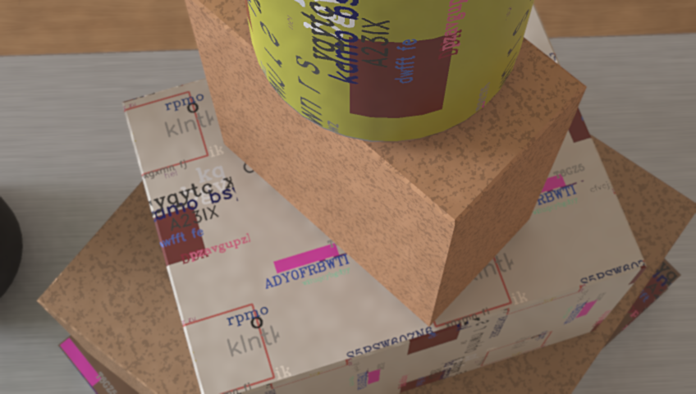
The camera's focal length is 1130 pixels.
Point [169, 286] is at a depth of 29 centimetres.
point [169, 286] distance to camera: 29 centimetres
